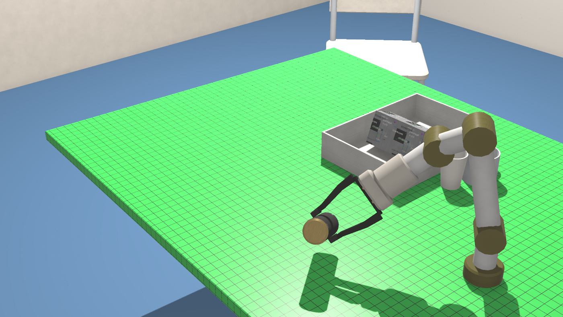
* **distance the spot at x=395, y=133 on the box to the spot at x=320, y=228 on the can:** 0.54 m
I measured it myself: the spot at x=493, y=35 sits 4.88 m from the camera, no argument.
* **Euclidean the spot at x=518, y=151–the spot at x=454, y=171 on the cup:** 0.31 m
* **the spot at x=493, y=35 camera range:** 4.88 m
